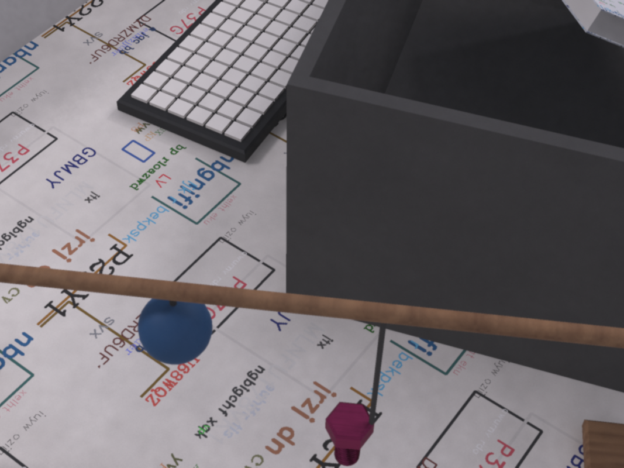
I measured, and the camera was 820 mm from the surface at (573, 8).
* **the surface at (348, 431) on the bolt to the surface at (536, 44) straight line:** 524 mm
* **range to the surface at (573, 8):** 820 mm
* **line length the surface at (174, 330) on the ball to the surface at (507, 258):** 251 mm
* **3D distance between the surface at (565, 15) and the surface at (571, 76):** 89 mm
